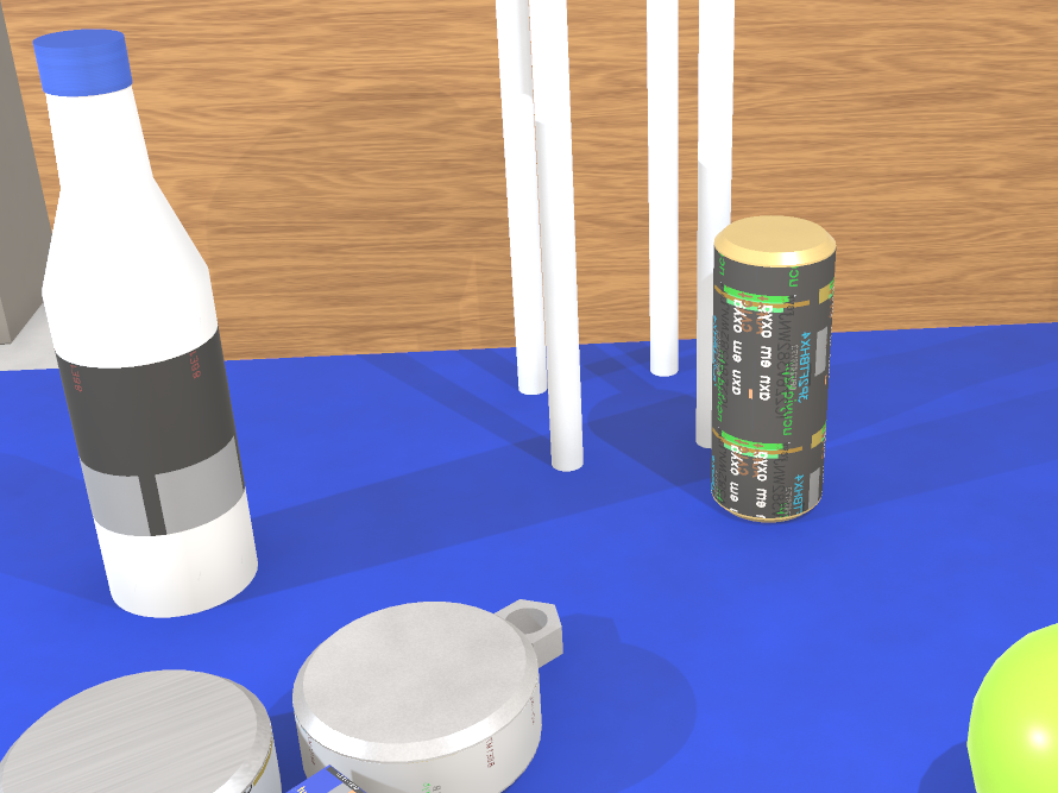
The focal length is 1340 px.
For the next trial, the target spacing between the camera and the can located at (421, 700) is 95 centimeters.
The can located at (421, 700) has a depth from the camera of 46 centimeters.
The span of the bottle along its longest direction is 23 centimeters.
